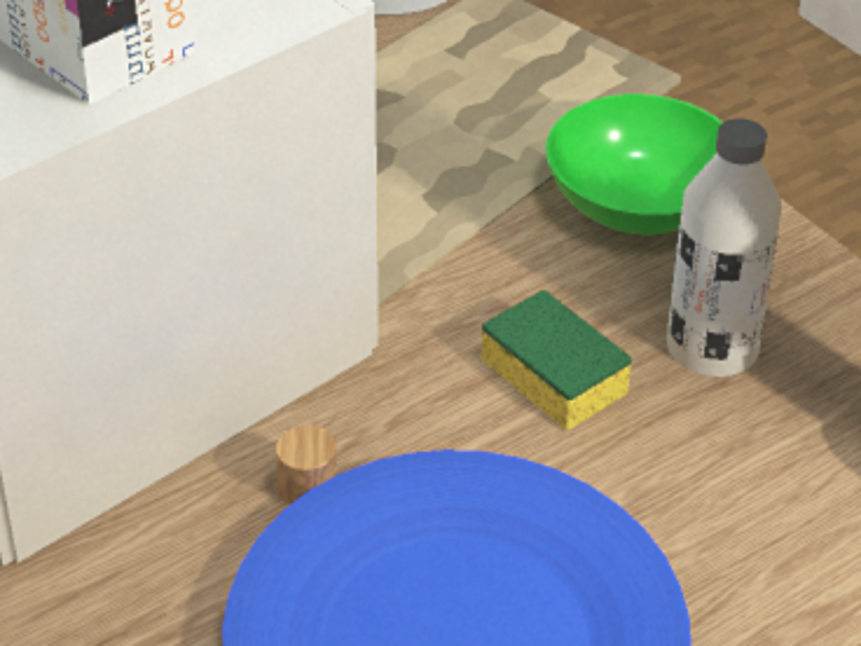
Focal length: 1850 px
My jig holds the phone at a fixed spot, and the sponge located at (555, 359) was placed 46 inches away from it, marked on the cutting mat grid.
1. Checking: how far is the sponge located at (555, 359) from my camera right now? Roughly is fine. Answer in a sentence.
It's 46 inches away.
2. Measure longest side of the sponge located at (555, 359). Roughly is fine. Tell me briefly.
4 inches.
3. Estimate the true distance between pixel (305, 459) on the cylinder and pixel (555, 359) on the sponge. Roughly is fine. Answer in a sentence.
I get 7 inches.
